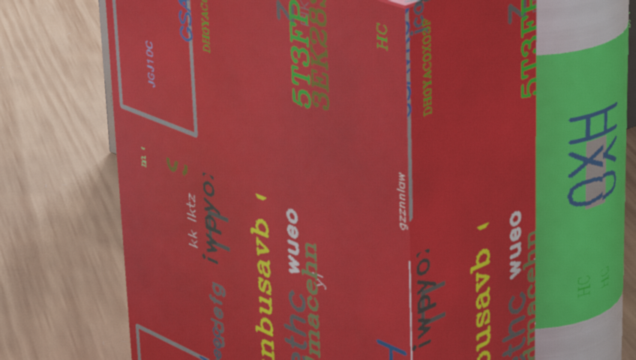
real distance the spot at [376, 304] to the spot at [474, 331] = 3.8 cm
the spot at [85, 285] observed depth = 101.7 cm
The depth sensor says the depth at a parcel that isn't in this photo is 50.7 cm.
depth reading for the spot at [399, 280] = 76.9 cm
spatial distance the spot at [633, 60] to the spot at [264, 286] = 38.2 cm
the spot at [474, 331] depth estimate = 79.4 cm
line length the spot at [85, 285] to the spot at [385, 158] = 29.4 cm
